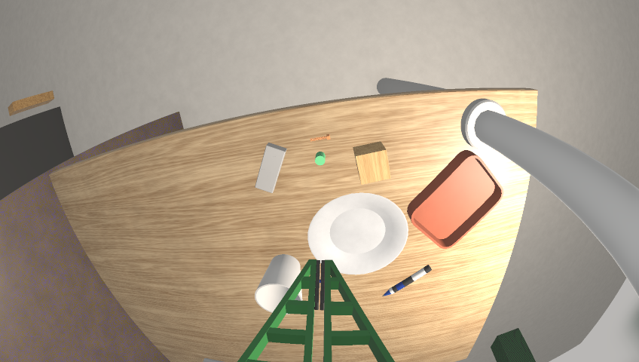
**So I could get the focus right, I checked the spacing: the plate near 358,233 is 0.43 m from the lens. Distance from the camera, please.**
That's 0.43 m.

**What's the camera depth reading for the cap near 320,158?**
Depth: 0.362 m.

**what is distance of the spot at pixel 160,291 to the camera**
That's 0.538 m.

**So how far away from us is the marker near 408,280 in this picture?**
It's 0.464 m away.

